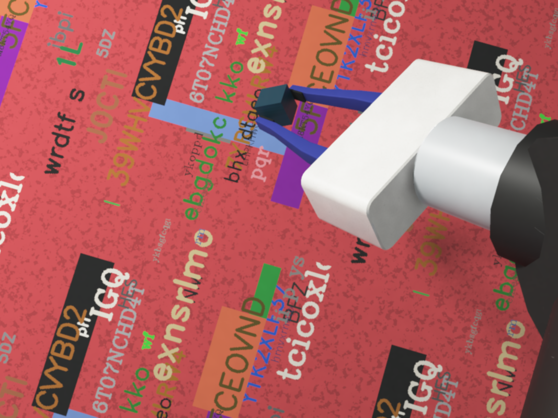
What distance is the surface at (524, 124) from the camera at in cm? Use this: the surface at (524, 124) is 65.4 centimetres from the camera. 65.4
